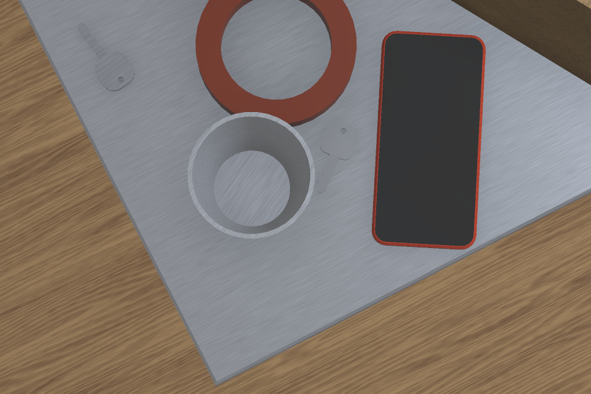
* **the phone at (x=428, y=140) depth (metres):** 1.83
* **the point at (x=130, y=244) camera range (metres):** 2.56
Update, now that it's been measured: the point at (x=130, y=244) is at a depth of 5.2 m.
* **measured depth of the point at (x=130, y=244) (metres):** 5.2
